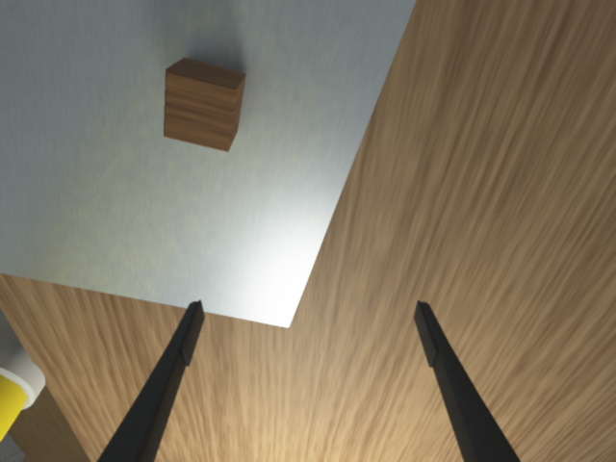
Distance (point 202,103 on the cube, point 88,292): 8.4 inches.
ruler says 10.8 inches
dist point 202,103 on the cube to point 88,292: 10.8 inches.
